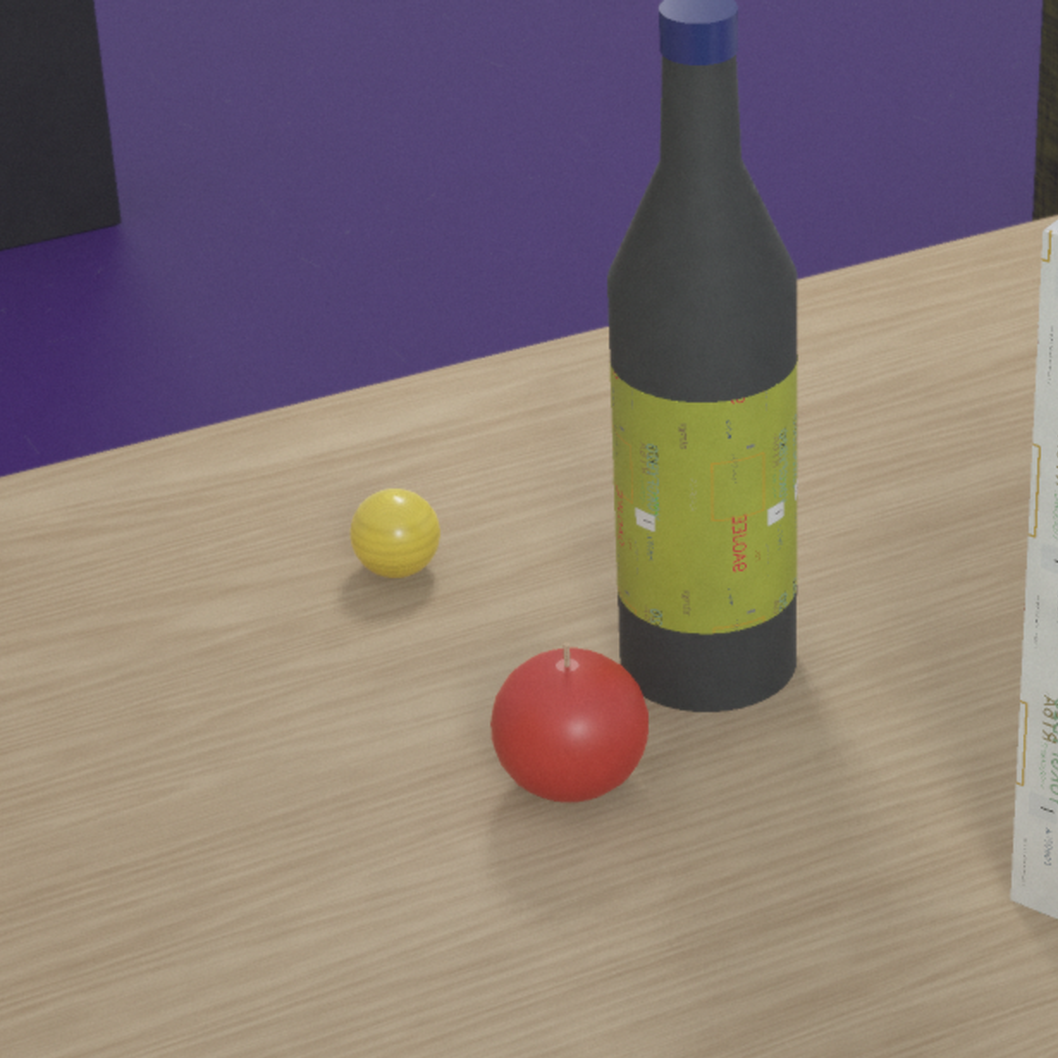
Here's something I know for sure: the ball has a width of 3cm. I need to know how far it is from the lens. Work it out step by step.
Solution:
True span = 3.0 cm, as given
Edge pixels: (350, 533), (439, 533)
Span in the image = 439 − 350 = 89 px
Focal length ≈ 3220 px
Distance = focal length × true span / span in the image = 3220 × 3.0 / 89 = 108.5 cm
